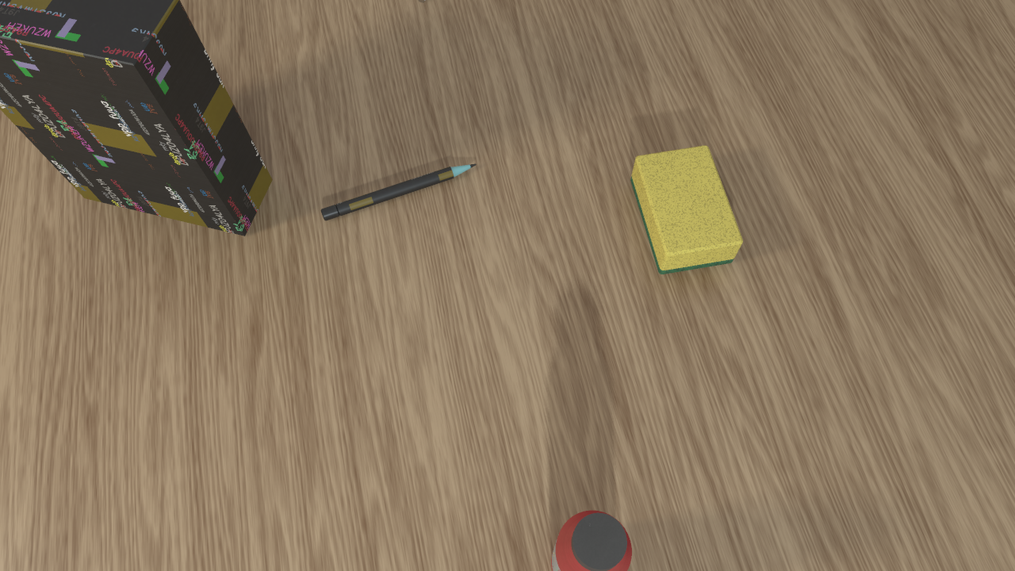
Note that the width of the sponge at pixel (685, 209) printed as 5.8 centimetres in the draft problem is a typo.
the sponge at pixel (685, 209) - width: 6.9 centimetres
